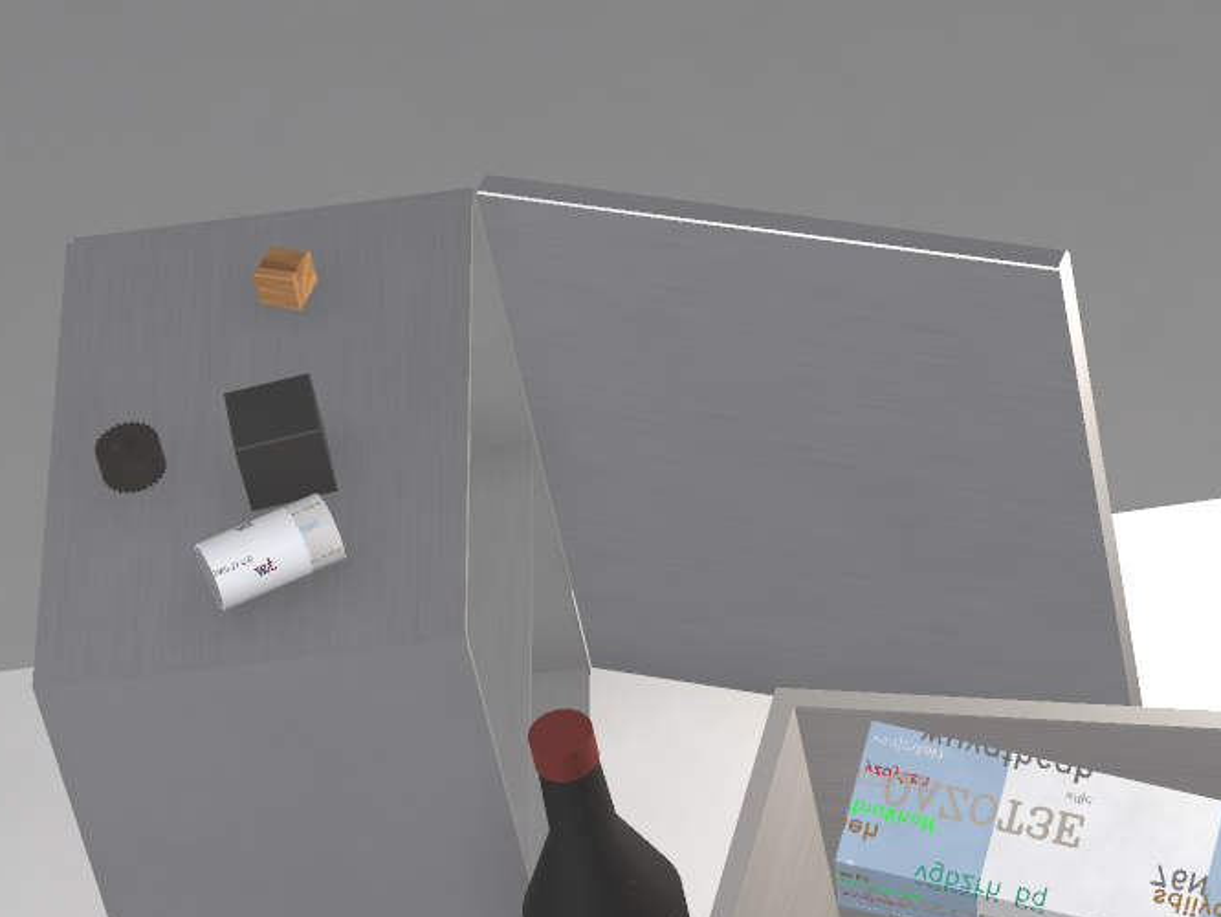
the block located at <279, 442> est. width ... 0.04 m
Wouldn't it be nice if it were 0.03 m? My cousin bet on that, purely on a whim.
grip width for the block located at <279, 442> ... 0.04 m
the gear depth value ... 3.21 m
